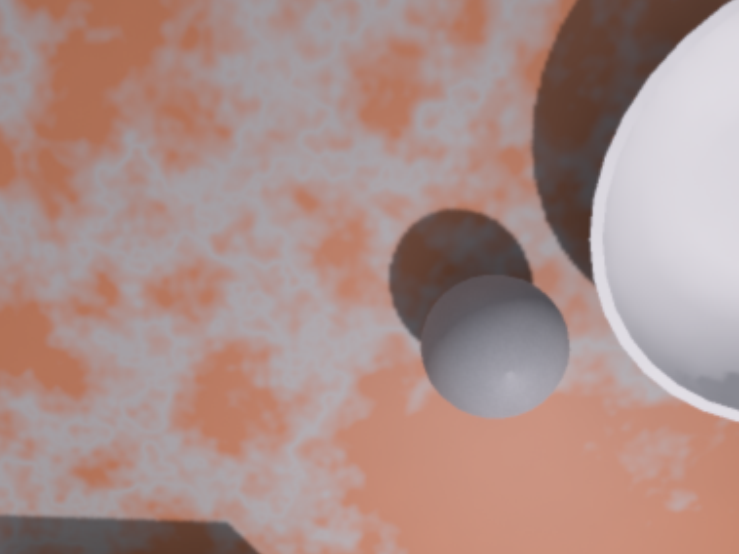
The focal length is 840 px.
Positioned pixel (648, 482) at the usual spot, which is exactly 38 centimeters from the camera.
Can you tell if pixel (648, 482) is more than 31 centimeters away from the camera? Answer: Yes
